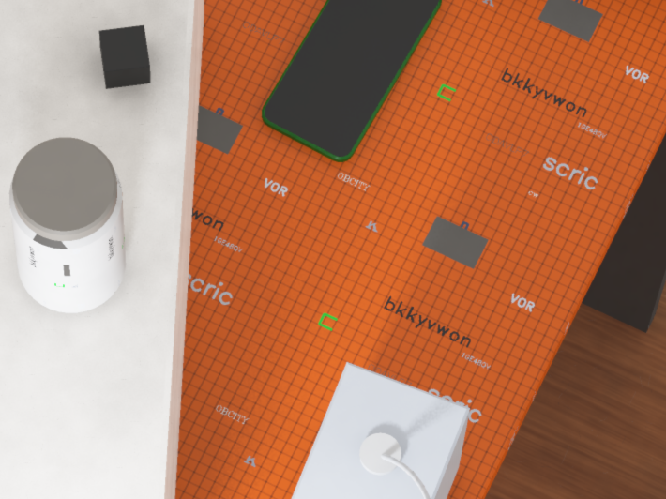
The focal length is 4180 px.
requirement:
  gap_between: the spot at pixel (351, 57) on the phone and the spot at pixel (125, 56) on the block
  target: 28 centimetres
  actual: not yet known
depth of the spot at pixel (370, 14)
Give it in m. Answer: approximately 3.08 meters
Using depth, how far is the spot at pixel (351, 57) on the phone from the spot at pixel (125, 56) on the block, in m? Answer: approximately 0.36 meters
